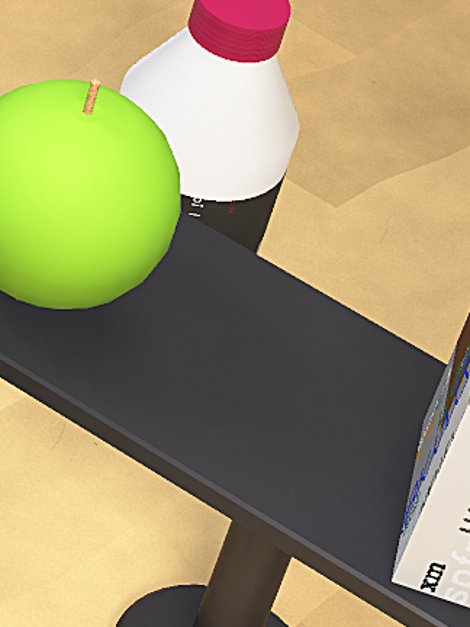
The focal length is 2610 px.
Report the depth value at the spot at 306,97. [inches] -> about 40.1 in
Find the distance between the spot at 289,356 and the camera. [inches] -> about 28.7 in
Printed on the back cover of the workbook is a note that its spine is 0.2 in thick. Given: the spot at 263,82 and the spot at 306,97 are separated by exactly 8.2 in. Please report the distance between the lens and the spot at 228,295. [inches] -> about 29.3 in
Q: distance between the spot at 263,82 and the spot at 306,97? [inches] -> 8.2 in
